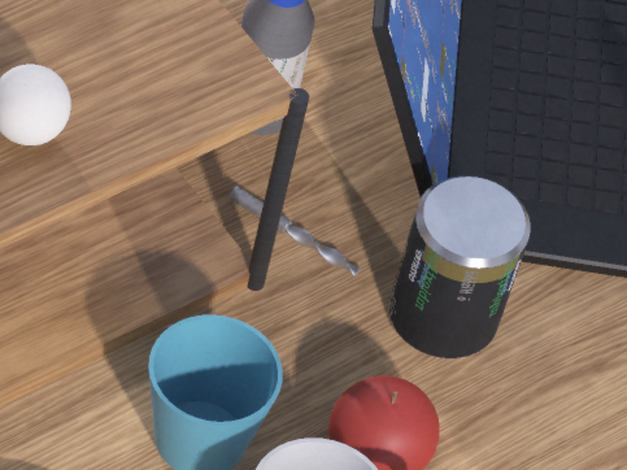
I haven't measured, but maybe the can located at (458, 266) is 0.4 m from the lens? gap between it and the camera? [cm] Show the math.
Physical size ≈ 7.3 cm
Endpoints: (404, 249), (512, 285)
Size in the image = √((512 − 404)² + (285 − 249)²) = 114 px
Focal length ≈ 3340 px
Distance = focal length × physical size ÷ size in the image = 3340 × 7.3 ÷ 114 = 213.9 cm
